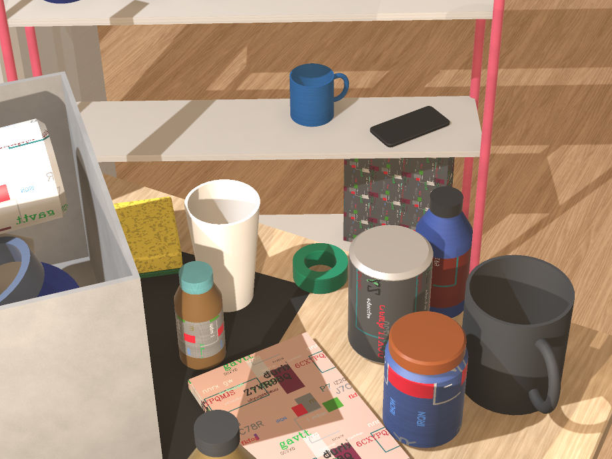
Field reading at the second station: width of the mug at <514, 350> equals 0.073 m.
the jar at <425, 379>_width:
0.056 m.
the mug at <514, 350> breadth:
0.073 m.
